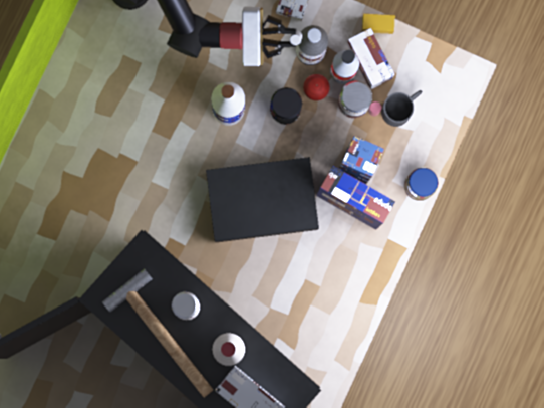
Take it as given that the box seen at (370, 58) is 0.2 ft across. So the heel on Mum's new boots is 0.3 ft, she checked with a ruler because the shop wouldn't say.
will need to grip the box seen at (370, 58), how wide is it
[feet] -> 0.2
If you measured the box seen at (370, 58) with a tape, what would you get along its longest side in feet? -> 0.4
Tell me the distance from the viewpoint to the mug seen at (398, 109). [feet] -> 14.2
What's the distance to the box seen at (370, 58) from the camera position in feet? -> 14
